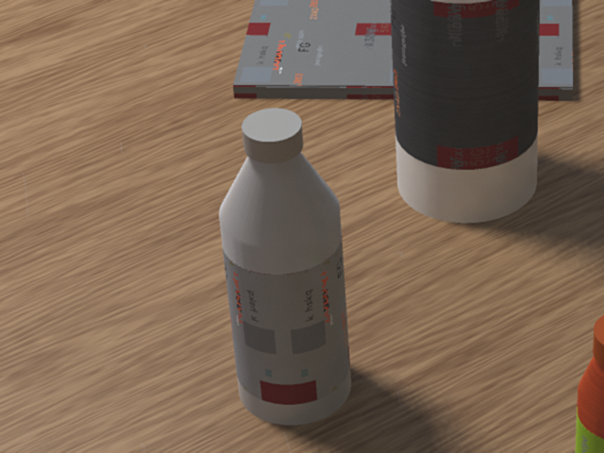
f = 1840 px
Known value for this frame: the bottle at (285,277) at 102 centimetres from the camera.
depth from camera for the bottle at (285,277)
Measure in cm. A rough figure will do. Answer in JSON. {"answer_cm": 102}
